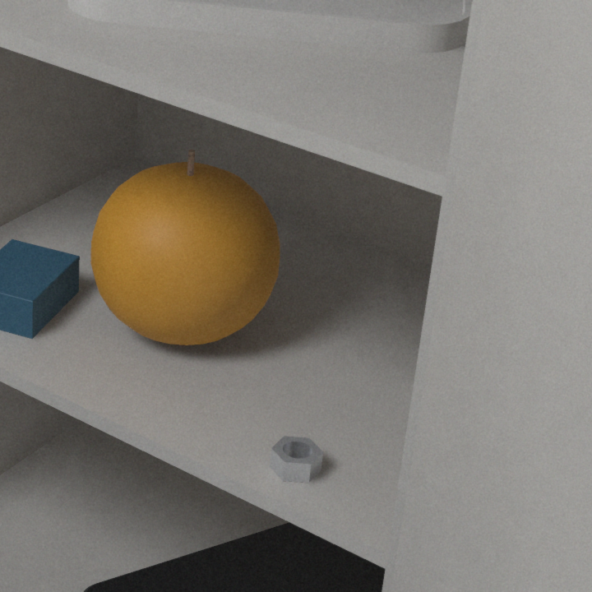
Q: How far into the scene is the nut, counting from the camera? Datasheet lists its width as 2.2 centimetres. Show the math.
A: Real size = 2.2 cm (from the question)
Opposite edges: (271, 457), (321, 461)
Size in pixels = sqrt((321 - 271)**2 + (461 - 457)**2) = 50 px
Focal length ~ 1600 px
Distance = focal length * real size / size in pixels = 1600 * 2.2 / 50 = 70.4 cm
